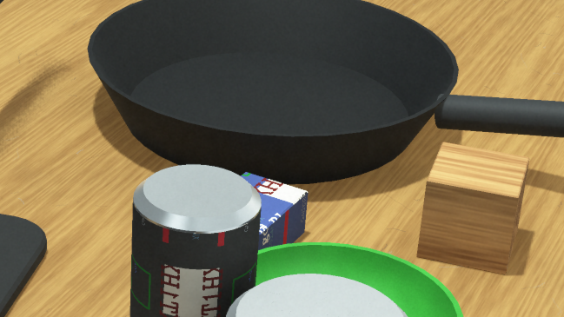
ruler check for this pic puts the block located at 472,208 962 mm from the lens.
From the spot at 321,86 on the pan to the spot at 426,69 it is 87 mm.
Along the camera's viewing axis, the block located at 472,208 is 962 mm out.
